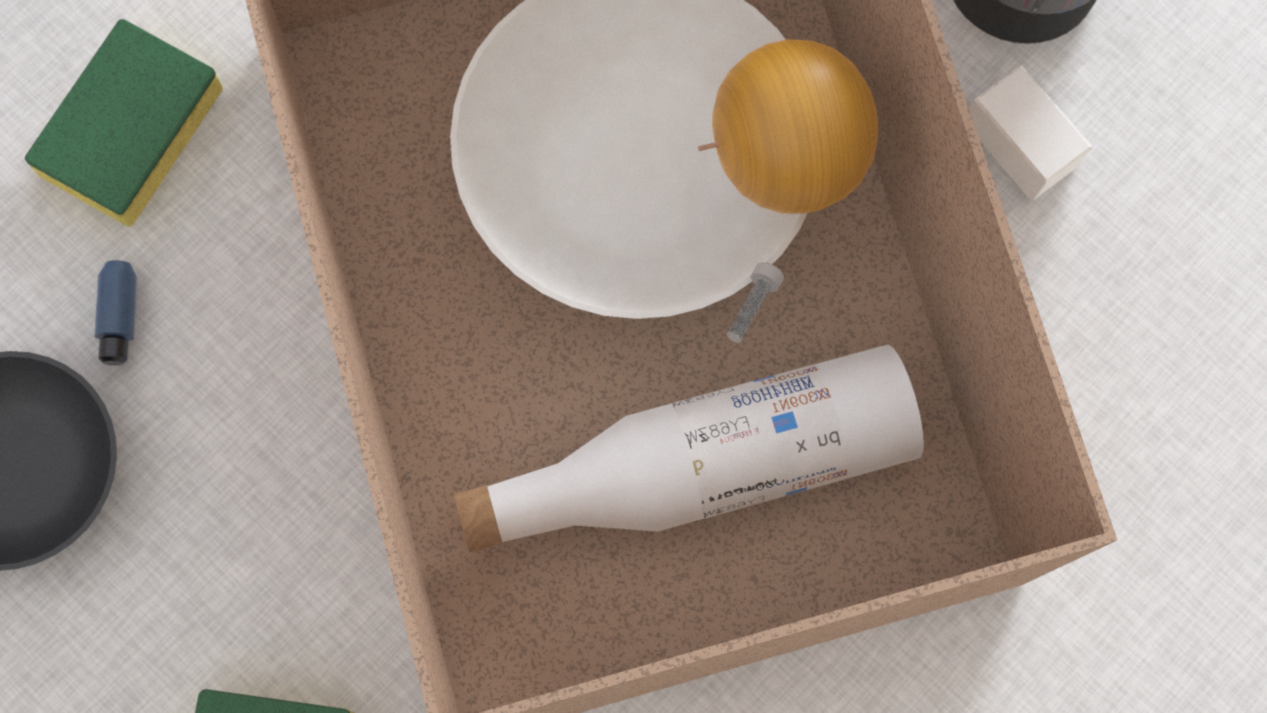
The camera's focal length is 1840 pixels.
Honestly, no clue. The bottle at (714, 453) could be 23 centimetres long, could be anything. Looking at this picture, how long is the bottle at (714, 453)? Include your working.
Distance ≈ 90.2 cm
Edge pixels: (462, 523), (915, 398)
Size in the image = sqrt((915 - 462)^2 + (523 - 398)^2) = 470 px
True size = distance * size in the image / focal length = 90.2 * 470 / 1840 = 23.0 cm
